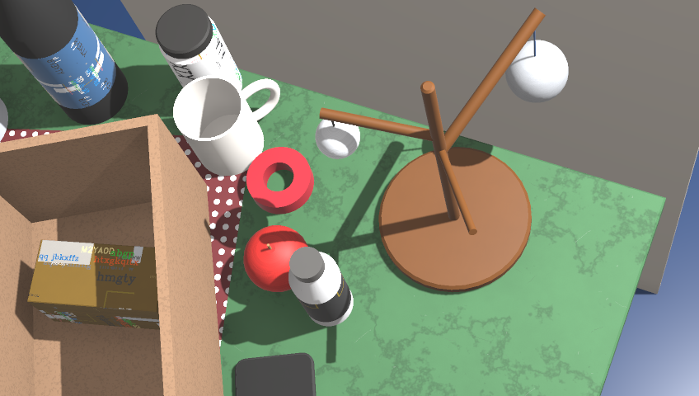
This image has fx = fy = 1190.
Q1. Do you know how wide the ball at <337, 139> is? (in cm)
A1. 3.8

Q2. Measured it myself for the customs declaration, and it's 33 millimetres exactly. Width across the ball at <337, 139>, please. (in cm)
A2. 3.3

